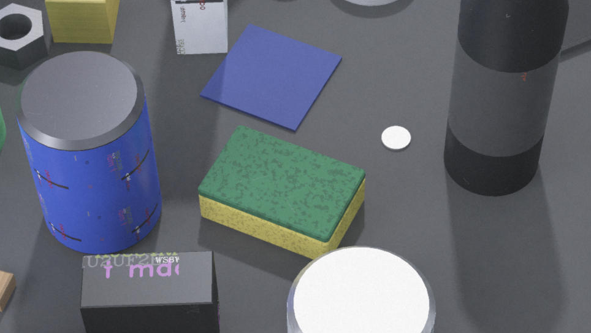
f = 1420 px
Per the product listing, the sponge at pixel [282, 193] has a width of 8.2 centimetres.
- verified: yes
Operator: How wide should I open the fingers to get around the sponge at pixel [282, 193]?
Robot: 8.2 centimetres
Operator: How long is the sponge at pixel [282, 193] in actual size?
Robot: 12 centimetres
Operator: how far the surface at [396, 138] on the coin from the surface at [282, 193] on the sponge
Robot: 13.1 centimetres
